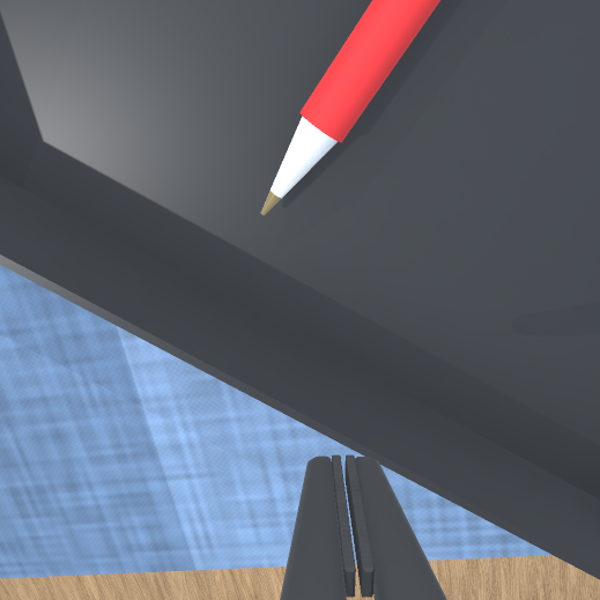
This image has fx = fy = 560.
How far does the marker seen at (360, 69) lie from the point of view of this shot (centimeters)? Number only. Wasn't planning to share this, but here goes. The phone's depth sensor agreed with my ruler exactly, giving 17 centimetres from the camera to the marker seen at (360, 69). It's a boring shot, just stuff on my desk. 17
